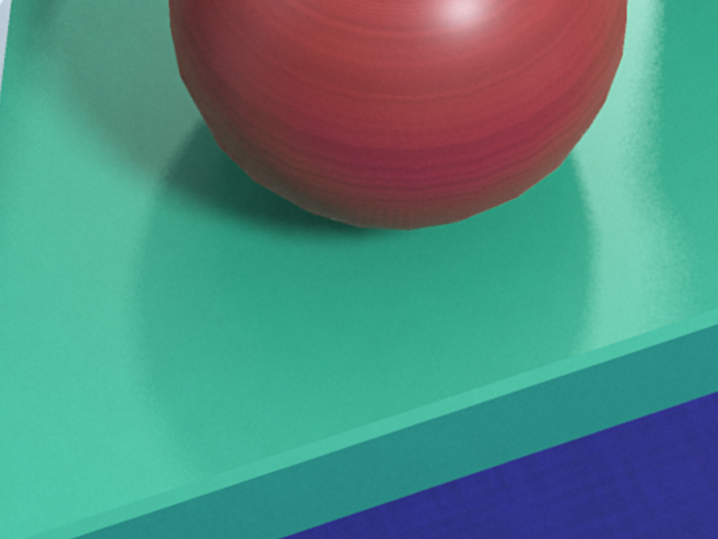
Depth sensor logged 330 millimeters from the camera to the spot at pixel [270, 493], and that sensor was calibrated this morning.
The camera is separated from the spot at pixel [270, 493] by 330 millimeters.
